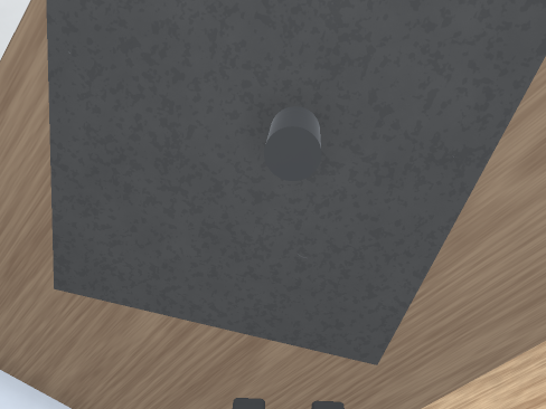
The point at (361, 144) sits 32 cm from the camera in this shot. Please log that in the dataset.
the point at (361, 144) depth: 32 cm
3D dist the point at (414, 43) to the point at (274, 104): 10.2 cm
